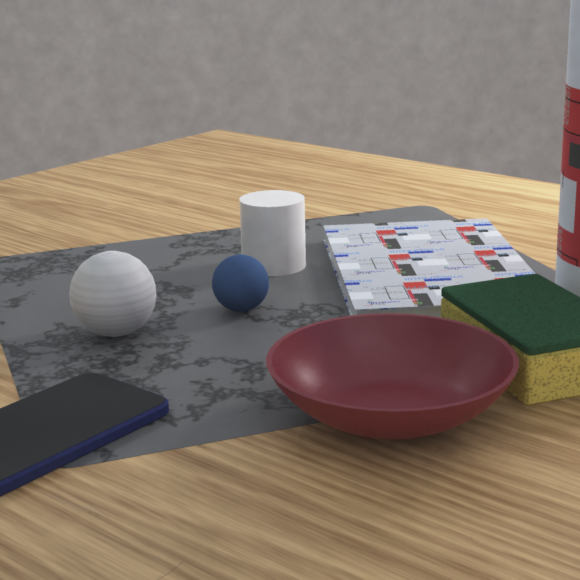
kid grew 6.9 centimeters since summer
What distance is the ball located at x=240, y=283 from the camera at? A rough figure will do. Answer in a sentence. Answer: The range from the camera to the ball located at x=240, y=283 is 78 centimeters.
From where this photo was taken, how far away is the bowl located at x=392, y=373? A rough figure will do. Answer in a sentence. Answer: The camera sees the bowl located at x=392, y=373 at a depth of 68 centimeters.
